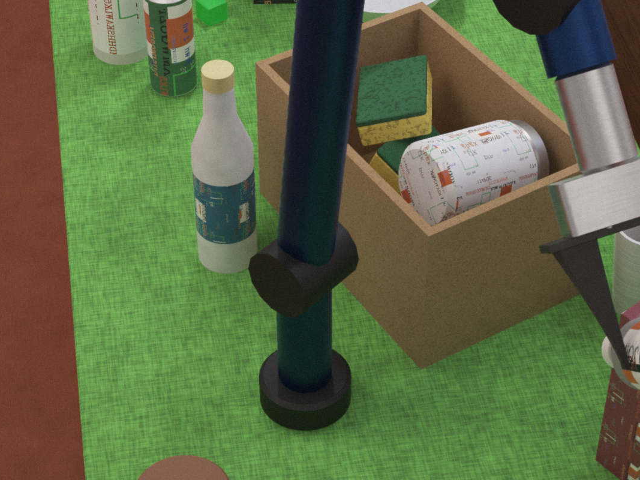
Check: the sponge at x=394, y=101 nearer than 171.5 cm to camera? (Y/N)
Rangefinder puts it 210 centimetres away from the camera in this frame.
N
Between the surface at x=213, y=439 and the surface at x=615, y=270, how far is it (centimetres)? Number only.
55.6
